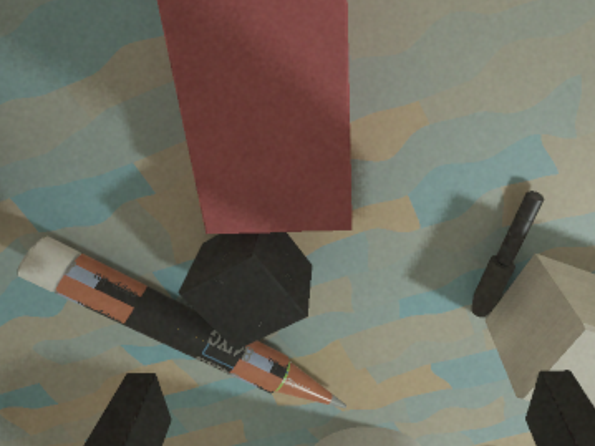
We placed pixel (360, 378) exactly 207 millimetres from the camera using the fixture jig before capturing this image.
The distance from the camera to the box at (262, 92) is 115 millimetres.
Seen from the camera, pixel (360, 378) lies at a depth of 207 millimetres.
